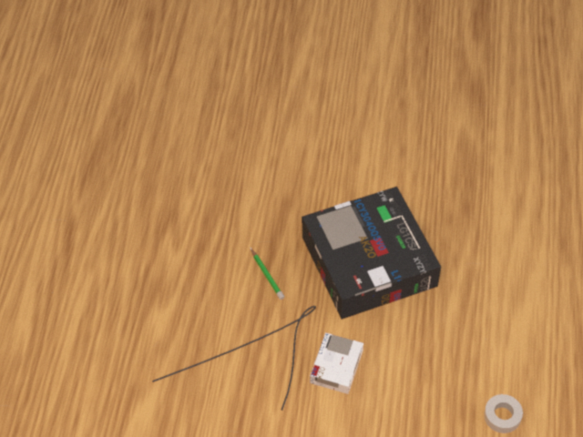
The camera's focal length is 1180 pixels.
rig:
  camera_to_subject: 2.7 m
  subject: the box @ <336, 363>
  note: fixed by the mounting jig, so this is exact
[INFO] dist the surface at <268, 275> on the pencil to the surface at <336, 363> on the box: 0.3 m
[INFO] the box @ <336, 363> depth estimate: 2.7 m
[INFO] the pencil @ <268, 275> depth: 2.87 m
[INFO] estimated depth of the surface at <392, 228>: 2.85 m
